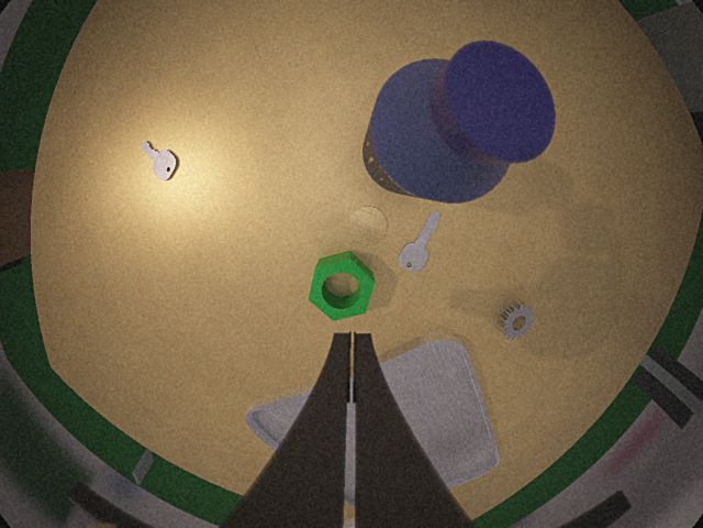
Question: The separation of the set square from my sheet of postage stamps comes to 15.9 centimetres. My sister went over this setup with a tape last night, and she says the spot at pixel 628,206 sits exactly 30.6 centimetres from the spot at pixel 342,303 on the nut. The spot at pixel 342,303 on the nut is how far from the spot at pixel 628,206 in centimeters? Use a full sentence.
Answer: The segment joining the spot at pixel 342,303 on the nut and the spot at pixel 628,206 has a length of 30.6 cm.

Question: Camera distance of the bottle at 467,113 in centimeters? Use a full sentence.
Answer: The camera is separated from the bottle at 467,113 by 4.6 cm.

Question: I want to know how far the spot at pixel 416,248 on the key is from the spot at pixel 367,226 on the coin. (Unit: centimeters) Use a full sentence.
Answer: Going straight from the spot at pixel 416,248 on the key to the spot at pixel 367,226 on the coin covers 3.7 cm.

